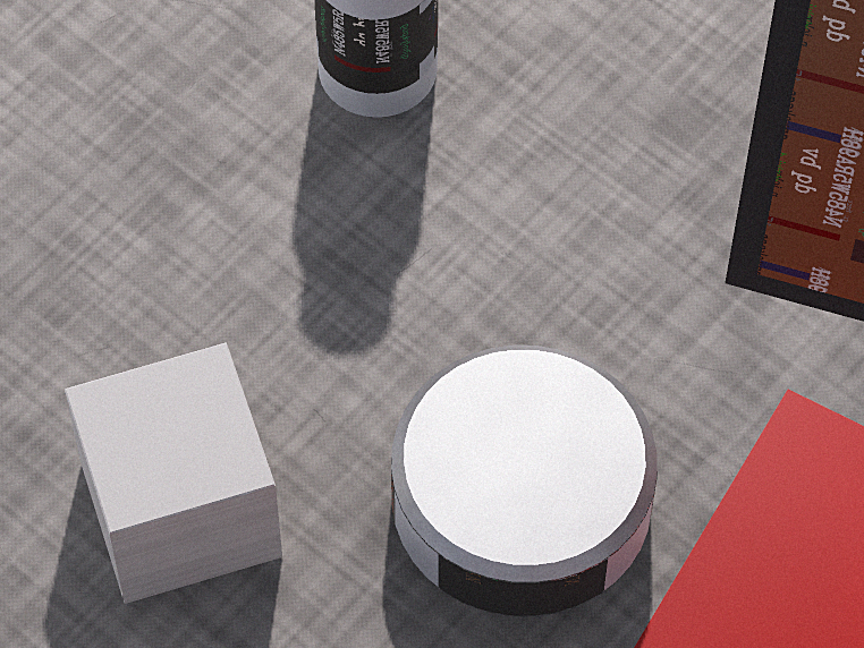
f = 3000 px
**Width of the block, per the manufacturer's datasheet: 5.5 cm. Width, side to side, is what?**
5.5 cm.

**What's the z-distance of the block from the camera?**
93.4 cm.

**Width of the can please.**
8.4 cm.

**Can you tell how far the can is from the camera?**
95 cm.

